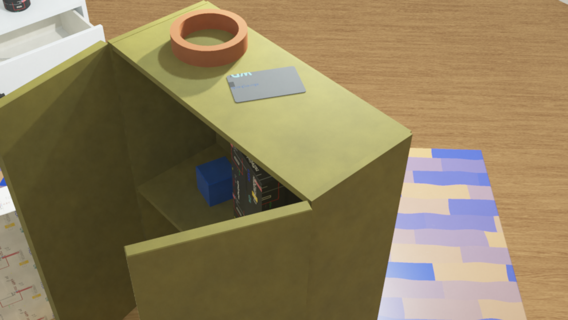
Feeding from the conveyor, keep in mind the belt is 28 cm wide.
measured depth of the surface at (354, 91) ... 306 cm
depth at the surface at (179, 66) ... 85 cm
